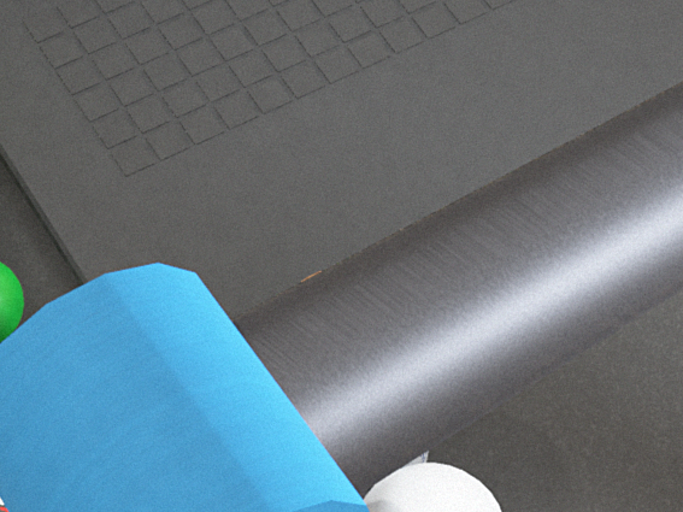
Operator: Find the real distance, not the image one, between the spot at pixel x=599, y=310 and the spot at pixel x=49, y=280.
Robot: 61.9 cm.
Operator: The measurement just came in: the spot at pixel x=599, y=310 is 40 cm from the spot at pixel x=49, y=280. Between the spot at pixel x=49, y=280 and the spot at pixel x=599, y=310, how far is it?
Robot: 40 cm.
